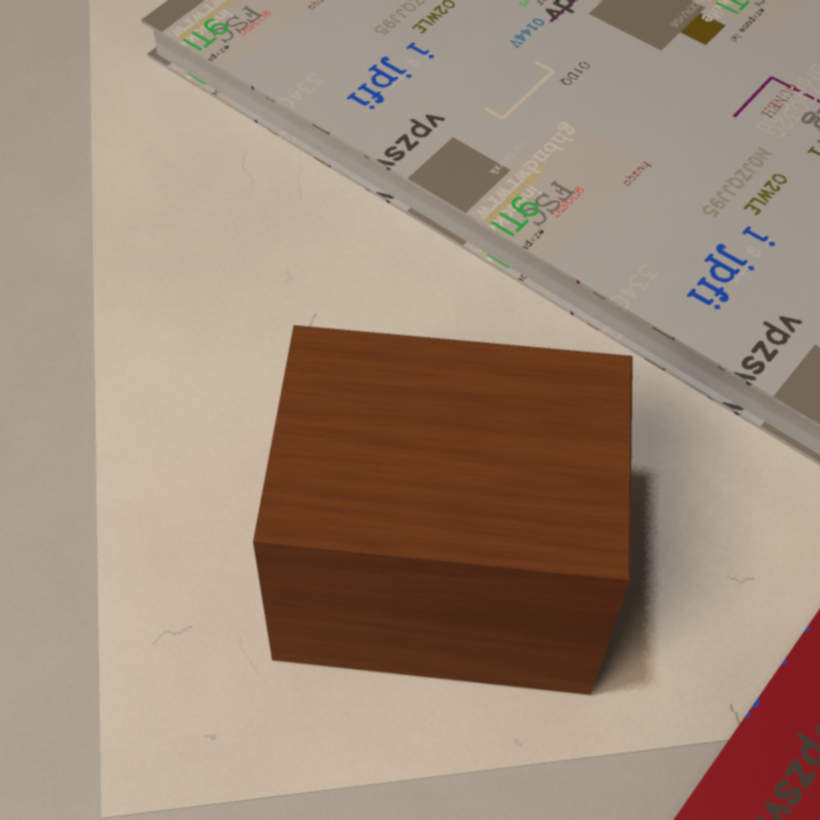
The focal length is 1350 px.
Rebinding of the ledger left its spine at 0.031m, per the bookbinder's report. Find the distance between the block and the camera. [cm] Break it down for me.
Real size ≈ 5.7 cm
Edges: (261, 493), (630, 527)
Apparent size = sqrt((630 - 261)^2 + (527 - 493)^2) = 371 px
Distance = focal length * real size / apparent size = 1350 * 5.7 / 371 = 20.7 cm
